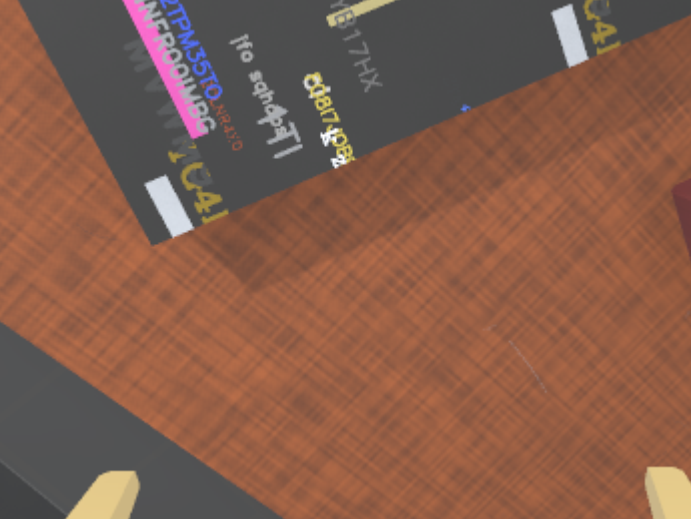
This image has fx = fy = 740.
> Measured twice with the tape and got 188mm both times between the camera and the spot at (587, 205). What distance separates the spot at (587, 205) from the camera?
188mm.
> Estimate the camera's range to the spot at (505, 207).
186mm.
